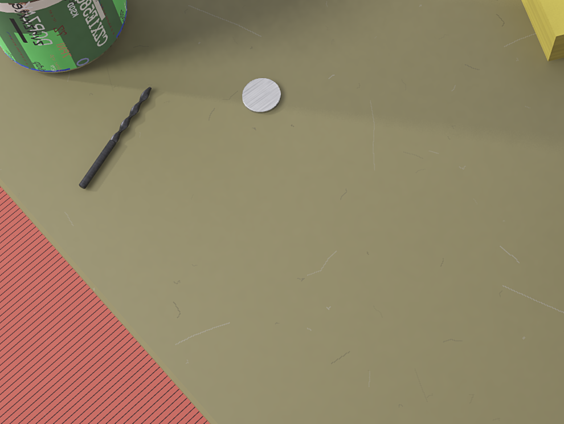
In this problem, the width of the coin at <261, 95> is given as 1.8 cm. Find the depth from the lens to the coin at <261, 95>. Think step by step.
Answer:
True size = 1.8 cm, as given
Edges: (242, 95), (280, 95)
Apparent size = 280 - 242 = 38 px
Focal length: about 940 px
Depth = focal length * true size / apparent size = 940 * 1.8 / 38 = 44.5 cm
